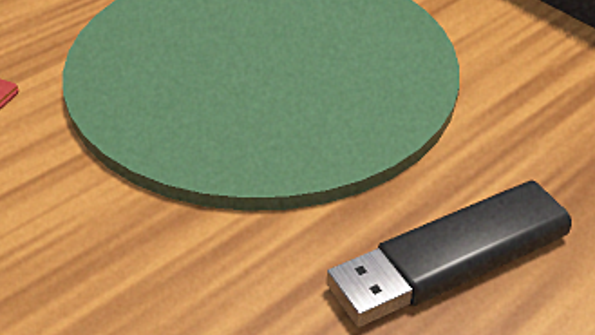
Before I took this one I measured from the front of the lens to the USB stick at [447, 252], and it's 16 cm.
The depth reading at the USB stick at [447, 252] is 16 cm.
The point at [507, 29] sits 22.9 cm from the camera.
